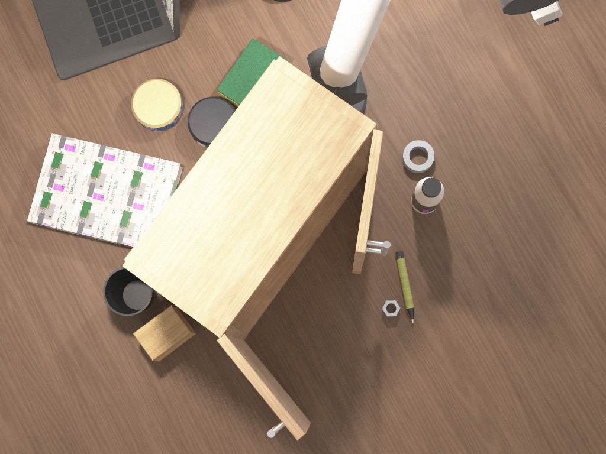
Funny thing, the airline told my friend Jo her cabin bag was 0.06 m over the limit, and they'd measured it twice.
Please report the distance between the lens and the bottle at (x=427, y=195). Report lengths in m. 1.59
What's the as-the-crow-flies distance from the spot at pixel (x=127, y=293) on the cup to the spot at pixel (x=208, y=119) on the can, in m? 0.32
